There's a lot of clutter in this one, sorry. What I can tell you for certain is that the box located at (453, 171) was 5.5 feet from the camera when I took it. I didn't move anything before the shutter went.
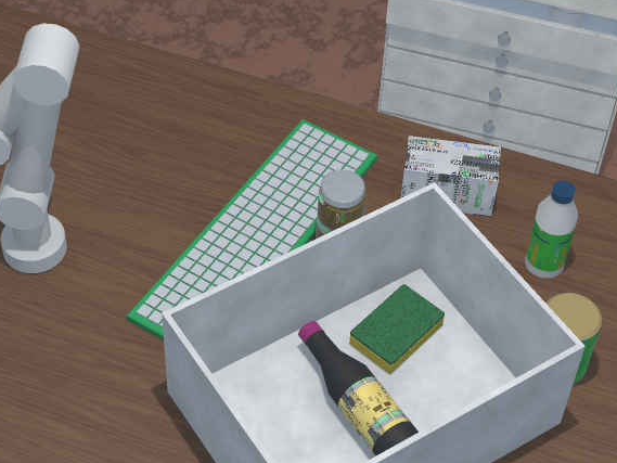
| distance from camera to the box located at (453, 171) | 5.5 feet |
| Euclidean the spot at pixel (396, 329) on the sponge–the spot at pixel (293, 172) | 0.9 feet |
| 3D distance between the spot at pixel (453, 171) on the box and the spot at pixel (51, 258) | 1.6 feet |
